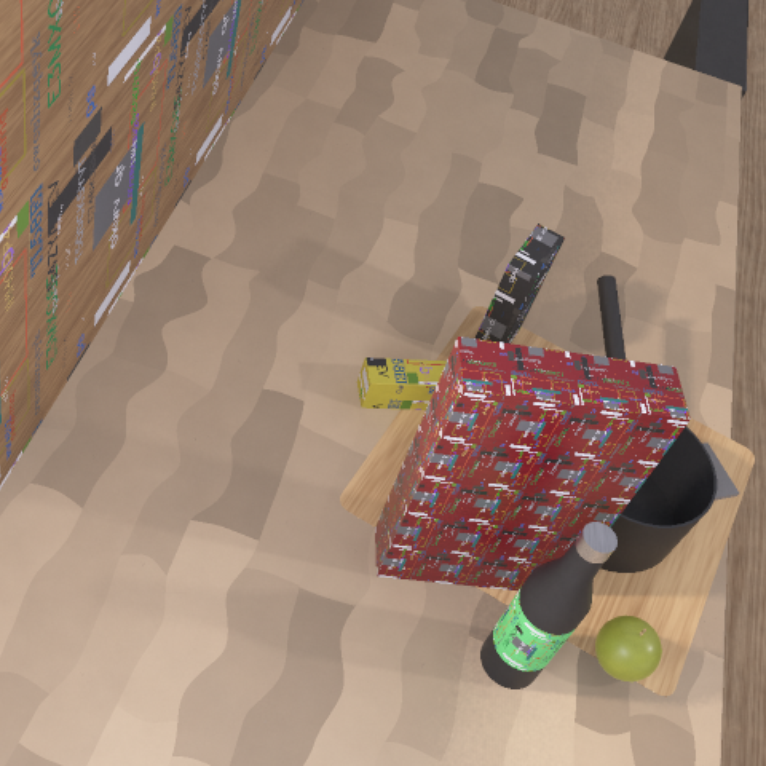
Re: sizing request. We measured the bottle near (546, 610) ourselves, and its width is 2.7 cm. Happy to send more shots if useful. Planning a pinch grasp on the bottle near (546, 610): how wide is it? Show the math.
Real size = 2.7 cm, as given
No estimate is needed, so the answer is 2.7 cm.
